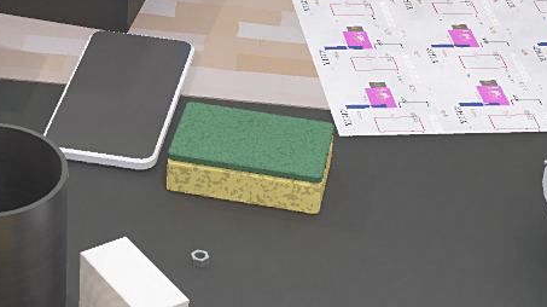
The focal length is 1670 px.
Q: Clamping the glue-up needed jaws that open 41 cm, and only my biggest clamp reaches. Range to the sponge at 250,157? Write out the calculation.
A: Actual size: about 9.9 cm
Edge pixels: (170, 144), (328, 169)
Size in pixels = sqrt((328 - 170)^2 + (169 - 144)^2) = 160 px
Distance = focal length * actual size / size in pixels = 1670 * 9.9 / 160 = 103.3 cm
